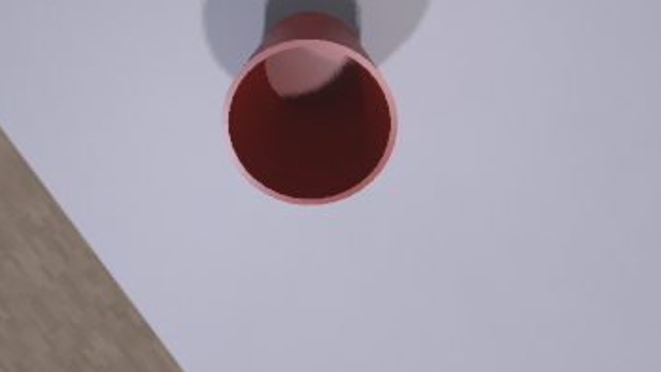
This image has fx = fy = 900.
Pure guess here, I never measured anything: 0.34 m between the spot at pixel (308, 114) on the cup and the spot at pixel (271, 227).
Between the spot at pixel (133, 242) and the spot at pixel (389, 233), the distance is 0.15 m.
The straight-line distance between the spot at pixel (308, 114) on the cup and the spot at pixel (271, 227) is 0.08 m.
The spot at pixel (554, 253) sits 0.53 m from the camera.
